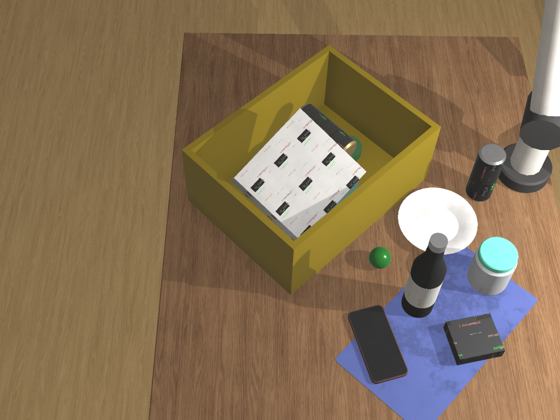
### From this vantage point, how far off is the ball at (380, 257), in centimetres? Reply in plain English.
The distance between the lens and the ball at (380, 257) is 158 cm.

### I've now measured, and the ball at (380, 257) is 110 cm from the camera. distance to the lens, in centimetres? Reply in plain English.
In camera coordinates, the ball at (380, 257) has a depth of 110 cm.

